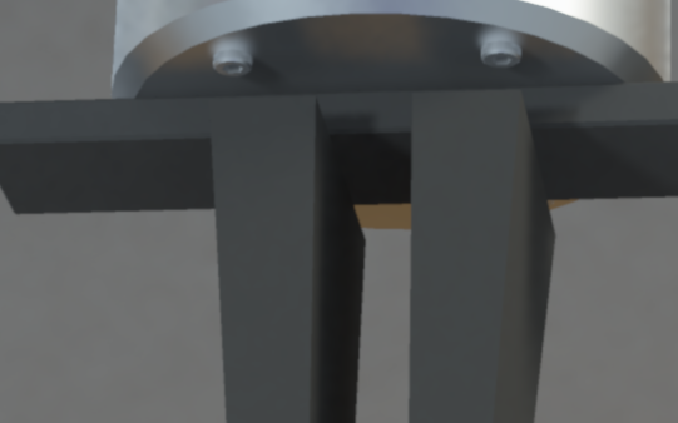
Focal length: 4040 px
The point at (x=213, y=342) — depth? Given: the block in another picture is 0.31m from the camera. Roughly 0.834m
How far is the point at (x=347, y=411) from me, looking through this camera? Roughly 0.526m
